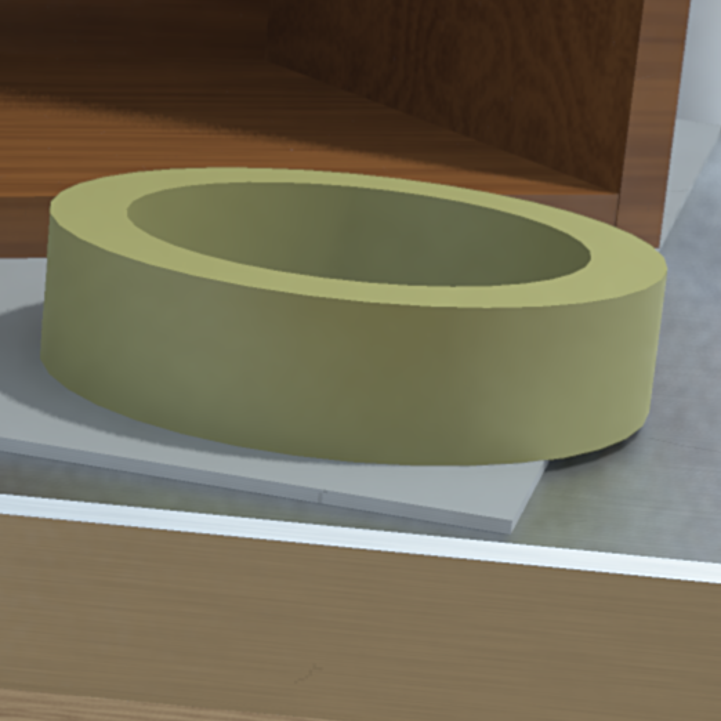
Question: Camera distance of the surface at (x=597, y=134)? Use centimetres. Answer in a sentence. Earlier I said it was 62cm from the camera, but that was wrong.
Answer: The surface at (x=597, y=134) sits 52.6 cm from the camera.

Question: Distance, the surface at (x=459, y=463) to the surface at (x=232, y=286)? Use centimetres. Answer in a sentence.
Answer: The surface at (x=459, y=463) and the surface at (x=232, y=286) are 4.2 cm apart.

